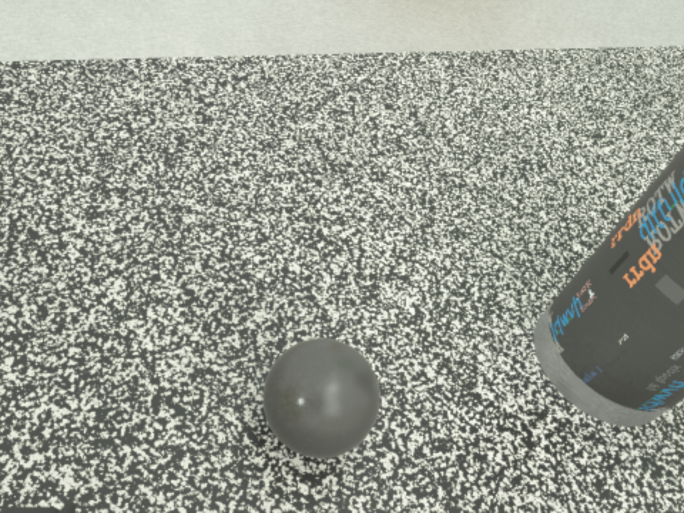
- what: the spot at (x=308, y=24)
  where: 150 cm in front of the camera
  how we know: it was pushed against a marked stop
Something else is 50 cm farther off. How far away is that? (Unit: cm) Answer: 200 cm
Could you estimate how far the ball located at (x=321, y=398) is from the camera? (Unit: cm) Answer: approx. 17 cm
